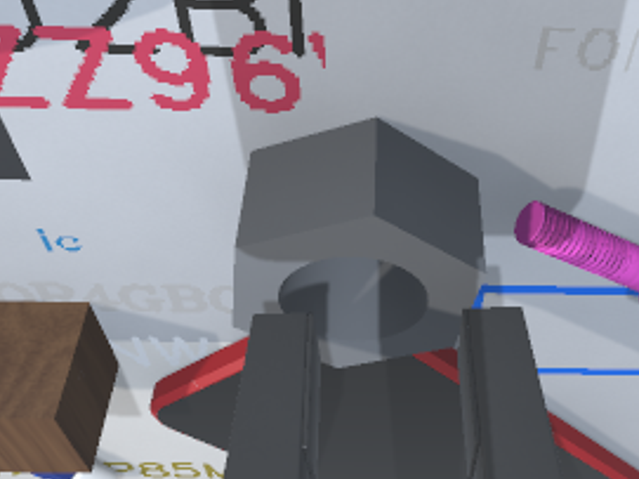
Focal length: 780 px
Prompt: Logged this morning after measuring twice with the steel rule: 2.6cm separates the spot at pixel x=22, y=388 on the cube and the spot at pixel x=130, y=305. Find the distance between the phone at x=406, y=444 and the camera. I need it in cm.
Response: 20.2cm

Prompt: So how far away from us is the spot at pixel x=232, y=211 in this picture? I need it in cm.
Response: 14.5cm

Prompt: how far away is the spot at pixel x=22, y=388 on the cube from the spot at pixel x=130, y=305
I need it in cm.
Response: 2.6cm

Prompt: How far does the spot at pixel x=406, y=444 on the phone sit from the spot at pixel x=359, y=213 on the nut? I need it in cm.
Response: 10.7cm

